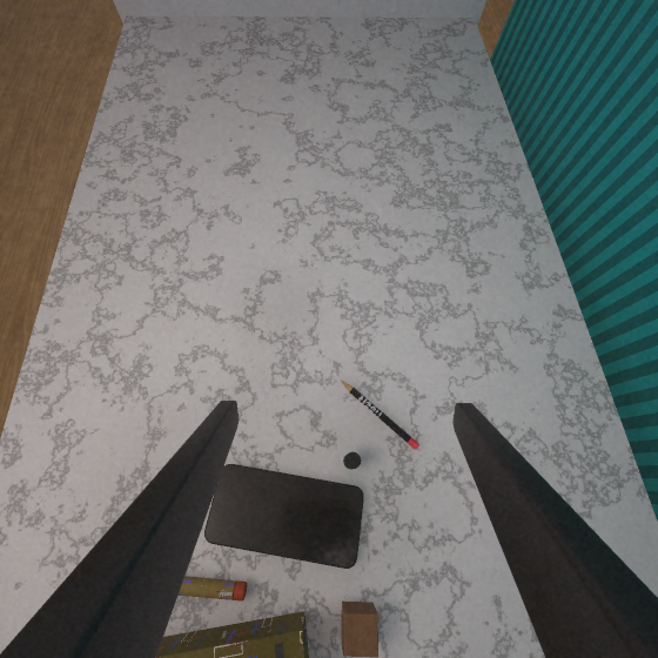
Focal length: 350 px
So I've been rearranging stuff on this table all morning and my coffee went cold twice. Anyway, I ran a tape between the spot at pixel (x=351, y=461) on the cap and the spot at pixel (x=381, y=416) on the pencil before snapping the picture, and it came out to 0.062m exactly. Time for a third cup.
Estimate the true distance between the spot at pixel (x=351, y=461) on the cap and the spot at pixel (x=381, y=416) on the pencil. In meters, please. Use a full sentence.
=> As the crow flies, the spot at pixel (x=351, y=461) on the cap to the spot at pixel (x=381, y=416) on the pencil is 0.062m.
